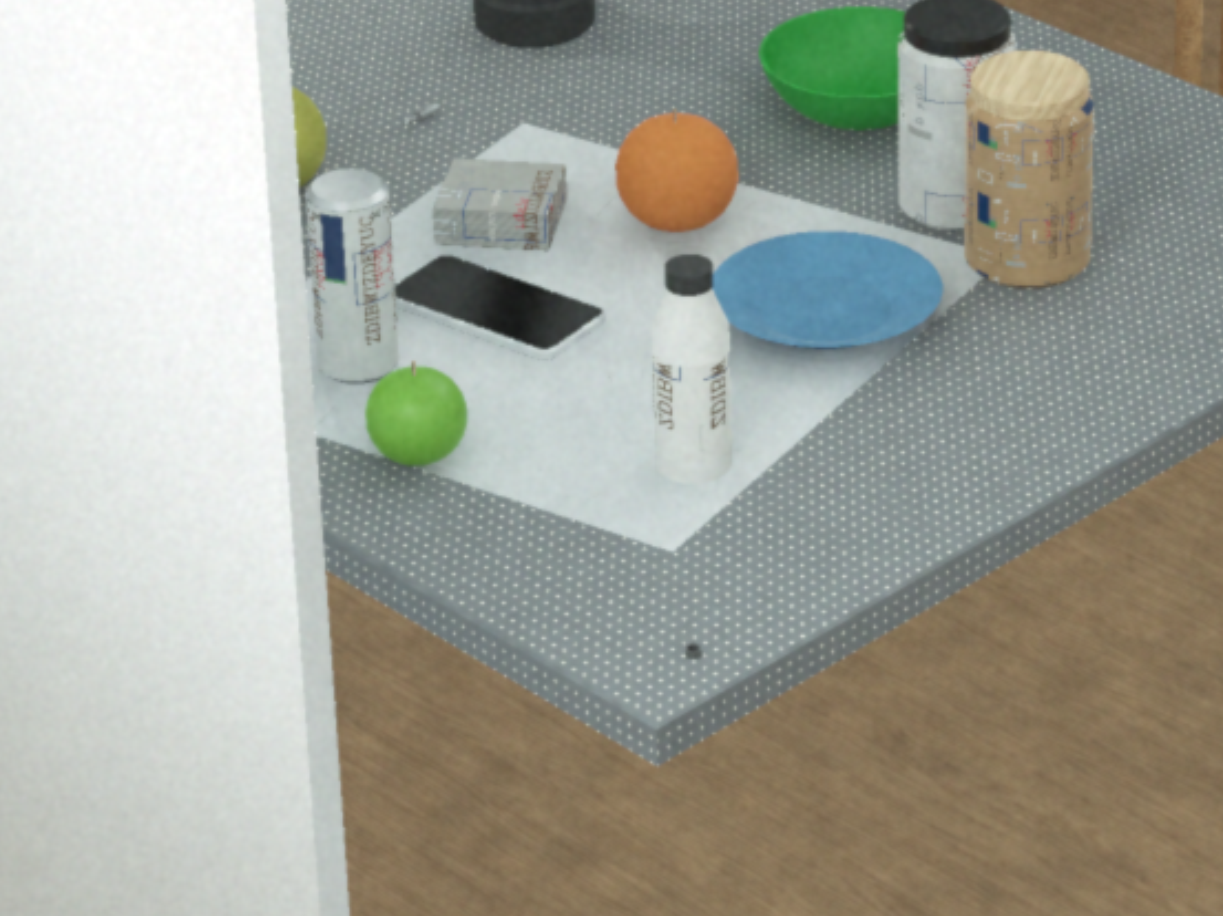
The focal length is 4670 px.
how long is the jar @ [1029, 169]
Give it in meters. 0.16
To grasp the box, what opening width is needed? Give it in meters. 0.09
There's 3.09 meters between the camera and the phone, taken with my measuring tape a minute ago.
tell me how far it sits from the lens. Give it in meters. 3.09
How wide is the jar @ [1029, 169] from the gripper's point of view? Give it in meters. 0.08
